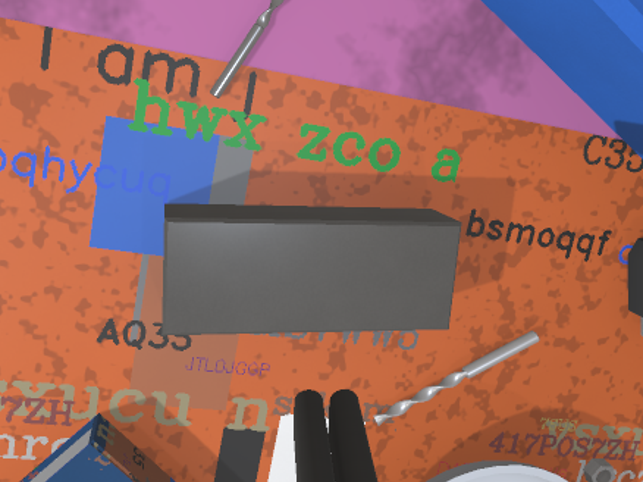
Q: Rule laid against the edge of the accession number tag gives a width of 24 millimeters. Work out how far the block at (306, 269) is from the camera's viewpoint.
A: About 167 millimeters.
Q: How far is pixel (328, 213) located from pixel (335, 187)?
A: About 15 millimeters.
